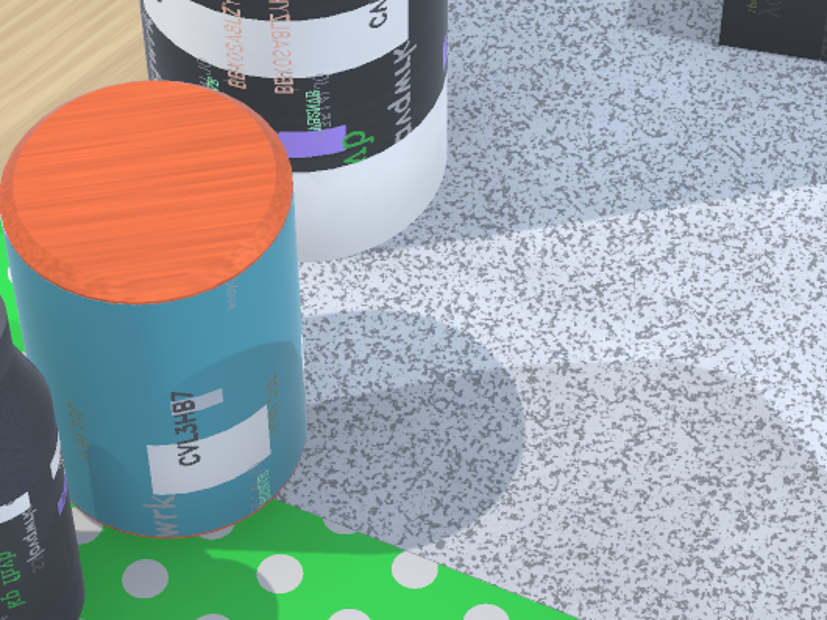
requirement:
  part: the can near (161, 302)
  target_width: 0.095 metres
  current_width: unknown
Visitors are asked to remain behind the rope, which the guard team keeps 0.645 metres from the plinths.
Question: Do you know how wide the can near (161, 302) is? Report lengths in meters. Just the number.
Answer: 0.072

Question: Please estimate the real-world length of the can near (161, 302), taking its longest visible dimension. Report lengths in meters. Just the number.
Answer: 0.126

